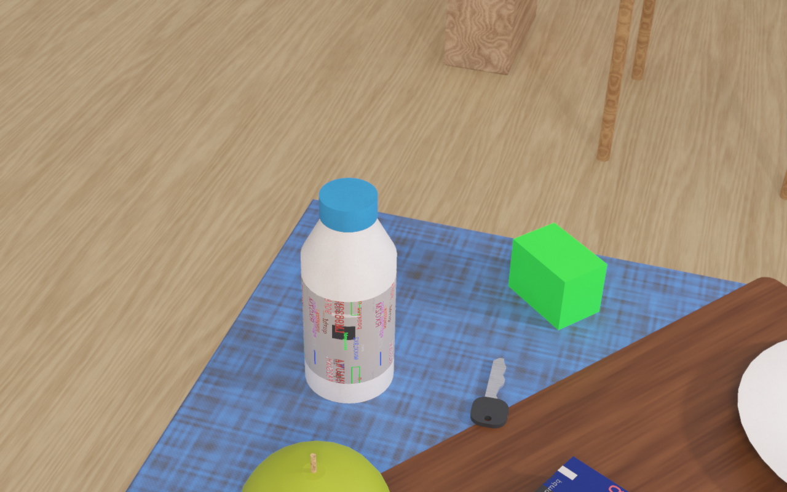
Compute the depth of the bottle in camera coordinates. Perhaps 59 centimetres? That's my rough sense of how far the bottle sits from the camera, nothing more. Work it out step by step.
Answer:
Actual size: about 4.9 cm
Edge pixels: (302, 290), (395, 290)
Apparent size = 395 - 302 = 93 px
Focal length: about 1140 px
Distance = focal length * actual size / apparent size = 1140 * 4.9 / 93 = 60.1 cm
